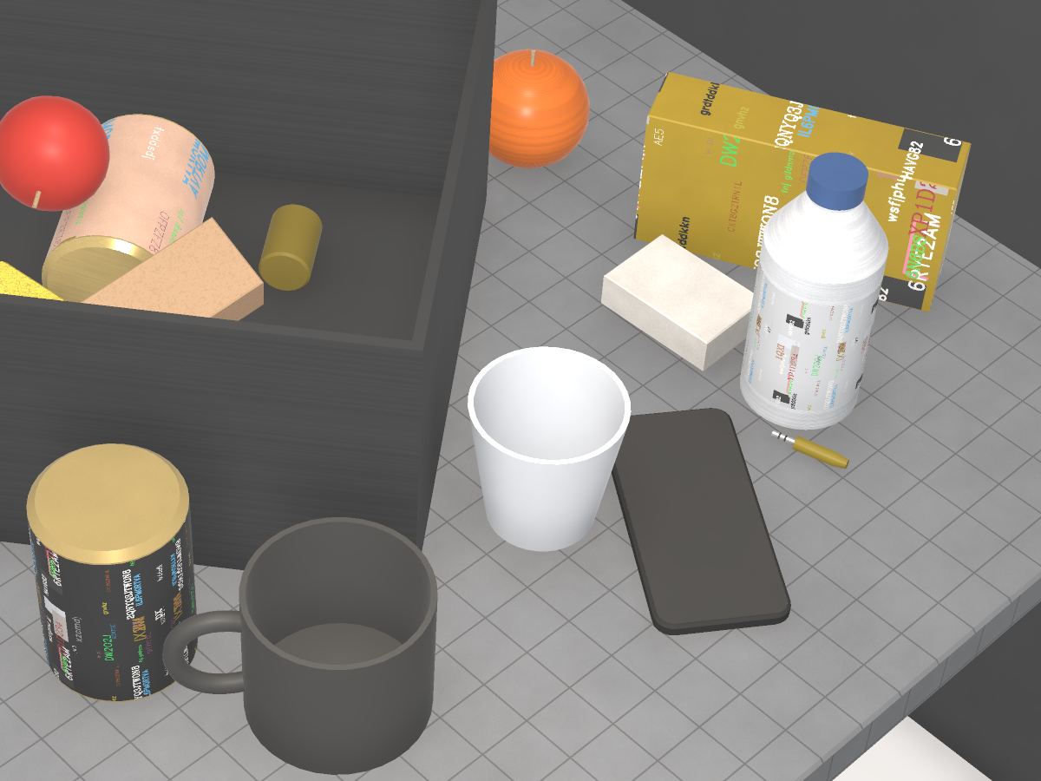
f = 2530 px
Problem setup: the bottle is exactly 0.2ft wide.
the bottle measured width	0.2ft
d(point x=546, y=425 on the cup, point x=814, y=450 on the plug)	0.5ft
